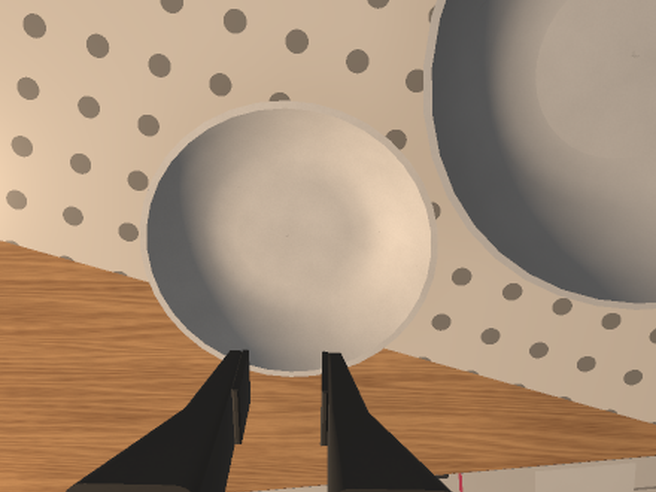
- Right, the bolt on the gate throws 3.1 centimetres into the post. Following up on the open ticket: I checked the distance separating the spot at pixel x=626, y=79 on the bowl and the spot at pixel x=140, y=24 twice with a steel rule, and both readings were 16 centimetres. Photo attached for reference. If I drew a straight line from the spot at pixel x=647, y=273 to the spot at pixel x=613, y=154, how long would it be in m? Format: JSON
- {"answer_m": 0.041}
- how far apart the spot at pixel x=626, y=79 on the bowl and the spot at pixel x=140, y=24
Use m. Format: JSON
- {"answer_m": 0.16}
